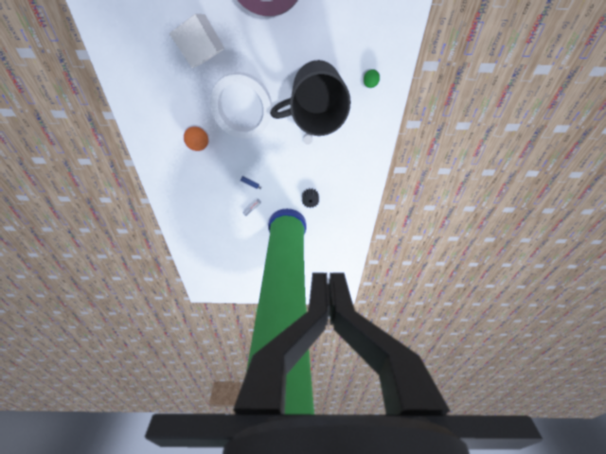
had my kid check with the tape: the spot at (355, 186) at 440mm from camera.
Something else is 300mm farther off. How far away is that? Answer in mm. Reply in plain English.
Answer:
That comes to 740mm.
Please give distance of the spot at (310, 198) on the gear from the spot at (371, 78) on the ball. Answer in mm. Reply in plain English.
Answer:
Straight line: 191mm.
